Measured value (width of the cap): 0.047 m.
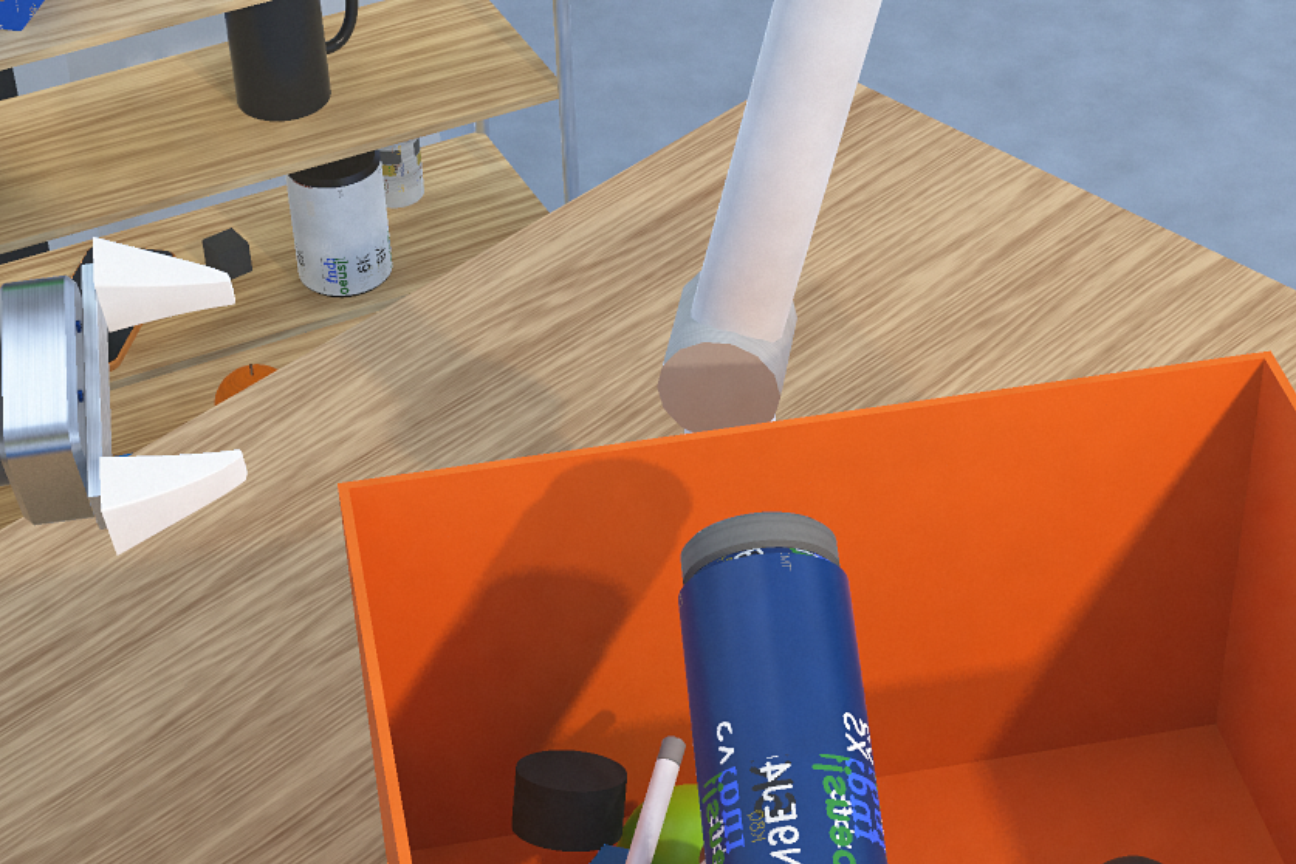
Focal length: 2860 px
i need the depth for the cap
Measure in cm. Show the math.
Physical size = 4.7 cm (your figure)
Edge pixels: (515, 796), (623, 805)
Size in pixels = √((623 − 515)² + (805 − 796)²) = 108 px
Distance from the camera = focal length × physical size / size in pixels = 2860 × 4.7 / 108 = 124.5 cm
